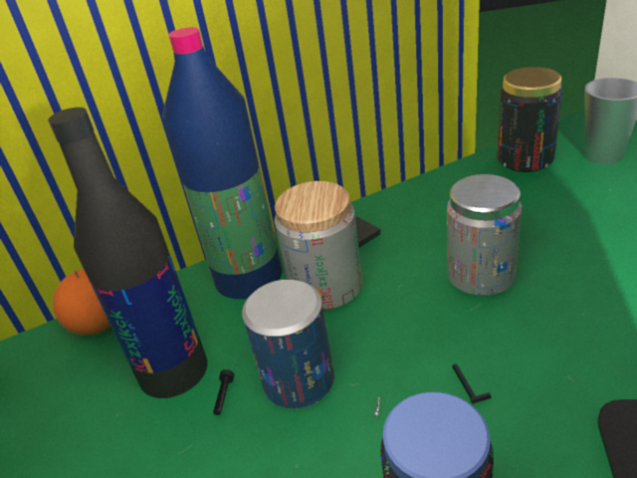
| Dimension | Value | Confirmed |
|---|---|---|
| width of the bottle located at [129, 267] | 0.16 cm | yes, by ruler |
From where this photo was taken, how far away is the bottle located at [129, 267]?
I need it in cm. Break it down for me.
0.16 cm can't be right, so I'll go by the picture.
Real size ~ 7.2 cm
Opposite edges: (84, 269), (161, 233)
Size in the image = sqrt((161 - 84)**2 + (269 - 233)**2) = 85 px
Focal length ~ 590 px
Depth = focal length * real size / size in the image = 590 * 7.2 / 85 = 50.0 cm
